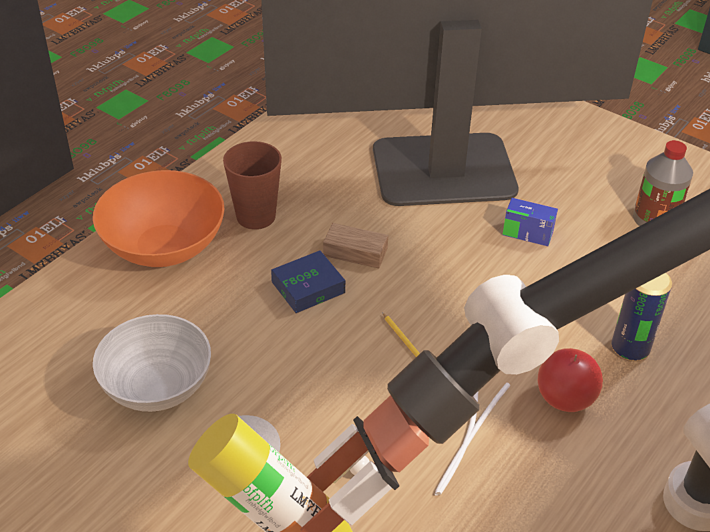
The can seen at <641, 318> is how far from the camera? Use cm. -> The can seen at <641, 318> sits about 133.8 cm away.
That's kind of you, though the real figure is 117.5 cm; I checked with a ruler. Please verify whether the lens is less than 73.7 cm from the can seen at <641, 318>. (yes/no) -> no
